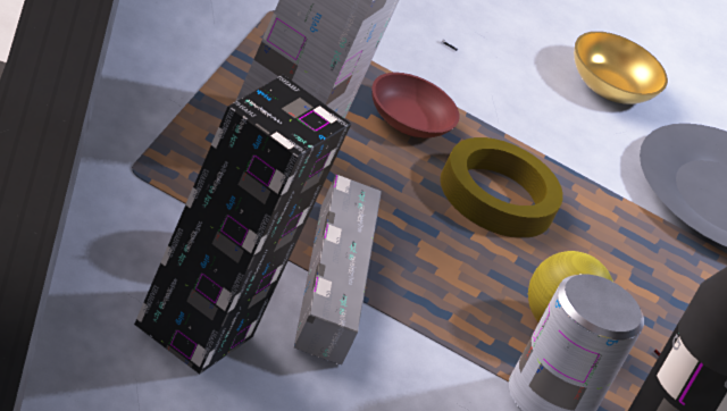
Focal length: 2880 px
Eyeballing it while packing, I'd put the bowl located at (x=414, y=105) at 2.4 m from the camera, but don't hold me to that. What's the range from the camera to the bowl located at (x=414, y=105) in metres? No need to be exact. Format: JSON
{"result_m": 2.6}
